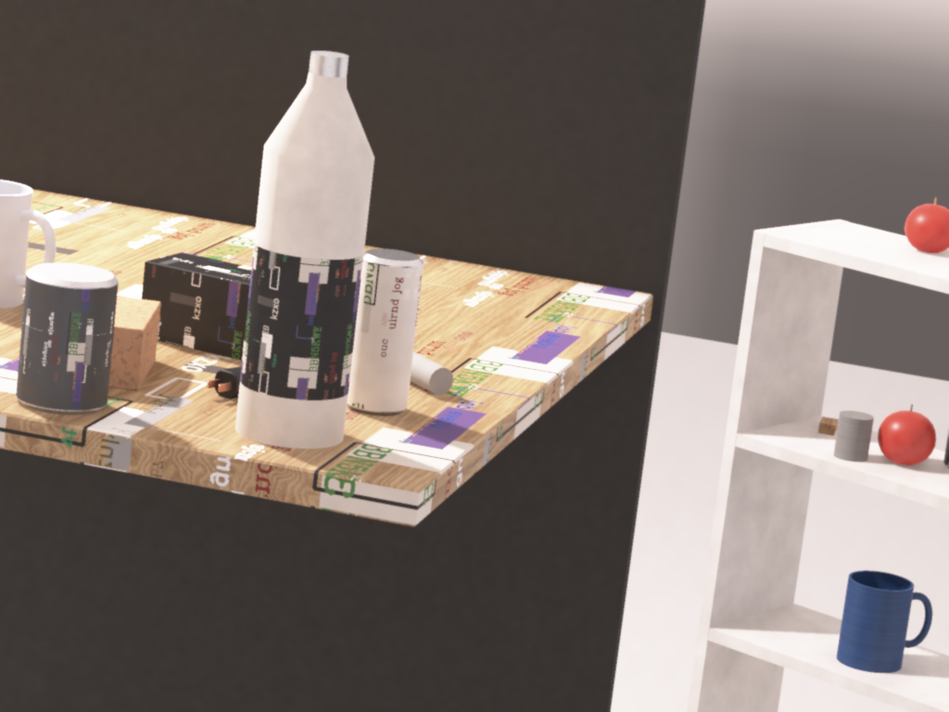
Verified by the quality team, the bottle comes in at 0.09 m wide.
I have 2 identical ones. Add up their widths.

0.18 m

